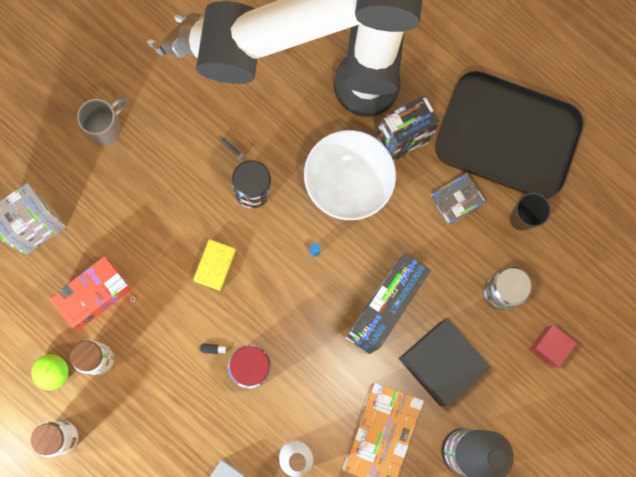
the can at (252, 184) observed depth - 6.3 feet
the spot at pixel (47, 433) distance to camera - 5.9 feet
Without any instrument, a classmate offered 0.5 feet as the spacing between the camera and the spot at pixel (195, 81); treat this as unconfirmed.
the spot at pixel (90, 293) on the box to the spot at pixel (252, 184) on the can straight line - 1.2 feet
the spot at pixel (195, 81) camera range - 6.7 feet
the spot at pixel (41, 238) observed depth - 6.4 feet
